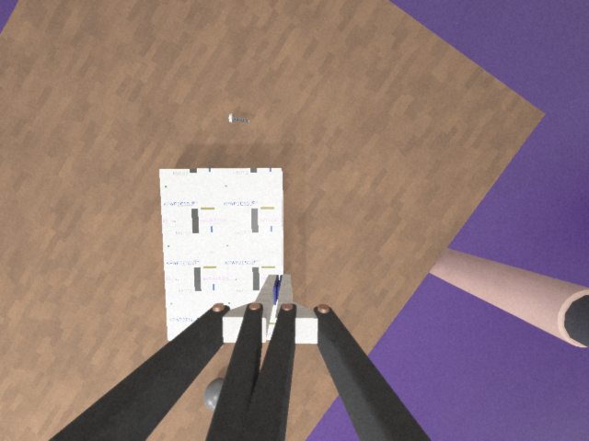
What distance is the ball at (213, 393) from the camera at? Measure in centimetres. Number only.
31.8
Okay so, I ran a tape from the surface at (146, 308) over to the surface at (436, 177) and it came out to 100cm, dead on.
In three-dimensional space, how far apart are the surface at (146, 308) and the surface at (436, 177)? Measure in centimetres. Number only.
100
